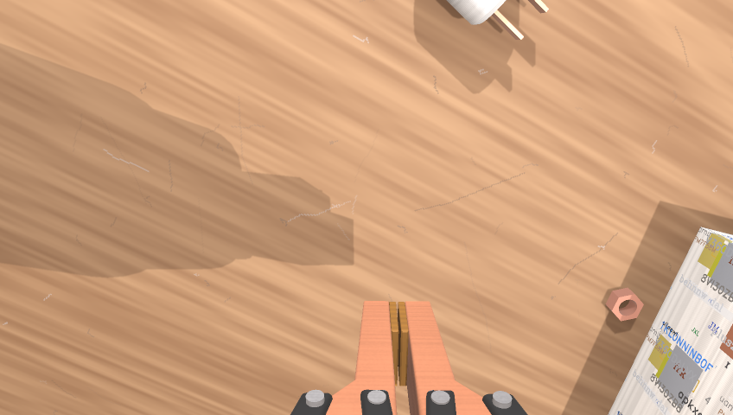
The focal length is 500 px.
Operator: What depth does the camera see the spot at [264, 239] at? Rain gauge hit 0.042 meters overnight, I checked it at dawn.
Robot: Around 0.229 meters
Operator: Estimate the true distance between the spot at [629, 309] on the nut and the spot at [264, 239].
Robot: Around 0.174 meters
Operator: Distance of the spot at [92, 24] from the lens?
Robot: Around 0.2 meters
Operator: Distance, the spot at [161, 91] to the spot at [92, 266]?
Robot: Around 0.09 meters
